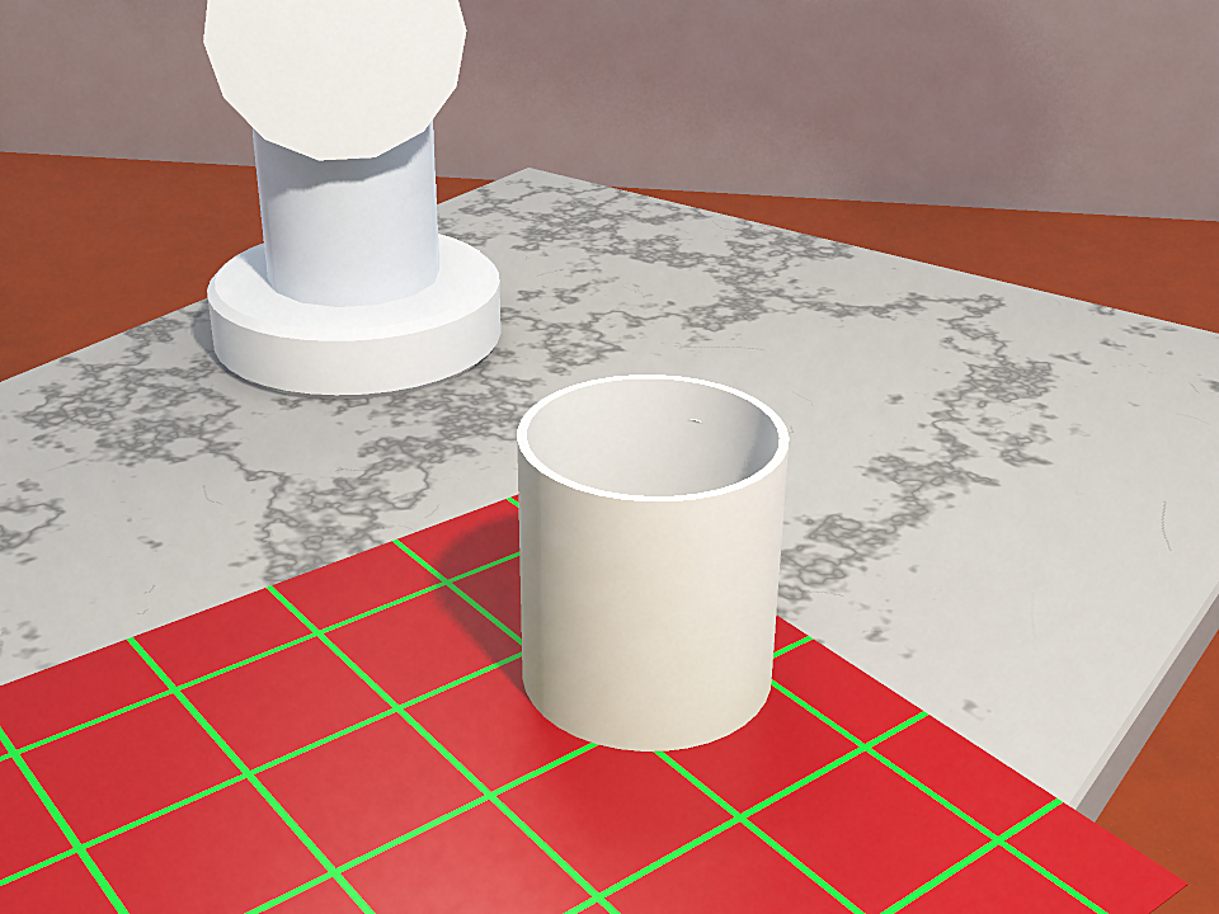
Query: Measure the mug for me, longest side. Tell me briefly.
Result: Probably 12.5 cm.
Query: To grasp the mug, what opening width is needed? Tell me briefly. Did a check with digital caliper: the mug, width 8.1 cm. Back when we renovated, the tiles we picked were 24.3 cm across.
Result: 8.1 cm
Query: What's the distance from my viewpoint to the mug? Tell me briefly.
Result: The depth is 45.9 cm.
